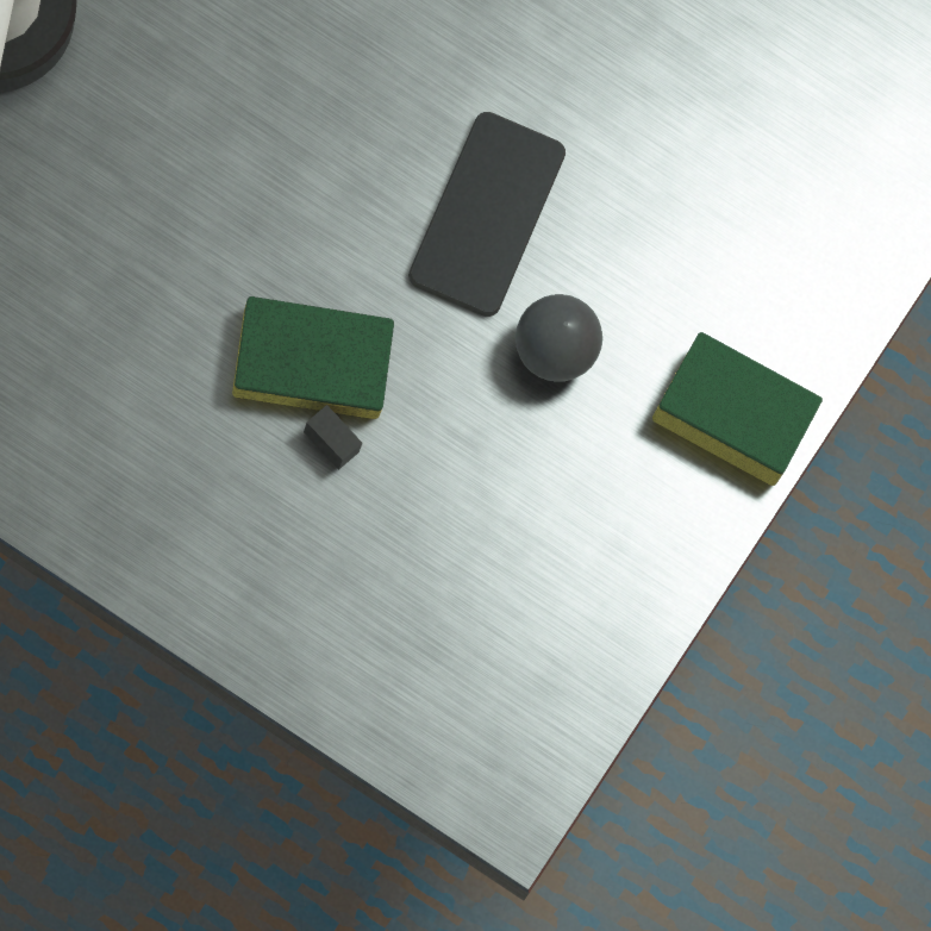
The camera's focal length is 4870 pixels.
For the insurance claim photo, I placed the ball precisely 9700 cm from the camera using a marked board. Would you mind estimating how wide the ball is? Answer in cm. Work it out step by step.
9700 cm can't be right, so I'll go by the picture.
Depth: about 368.8 cm
Endpoints: (516, 338), (601, 338)
Size in pixels = 601 - 516 = 85 px
True size = depth * size in pixels / focal length = 368.8 * 85 / 4870 = 6.4 cm
